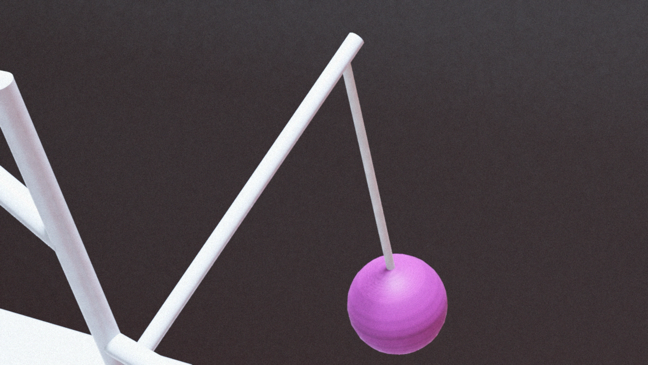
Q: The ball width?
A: Just about 42 mm.
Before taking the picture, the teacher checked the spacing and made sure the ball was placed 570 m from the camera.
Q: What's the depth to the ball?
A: Roughly 570 mm. The 570 m figure must have the wrong number or unit.
